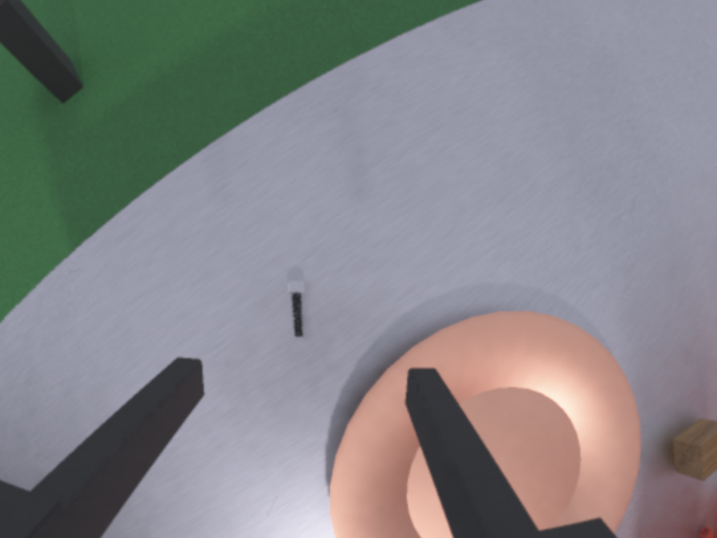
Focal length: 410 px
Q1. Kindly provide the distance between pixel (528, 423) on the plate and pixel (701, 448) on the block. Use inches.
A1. 5.7 inches

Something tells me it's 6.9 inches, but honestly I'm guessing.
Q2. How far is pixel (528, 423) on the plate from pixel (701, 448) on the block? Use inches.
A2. 5.7 inches

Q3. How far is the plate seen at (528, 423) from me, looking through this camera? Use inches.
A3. 8.5 inches

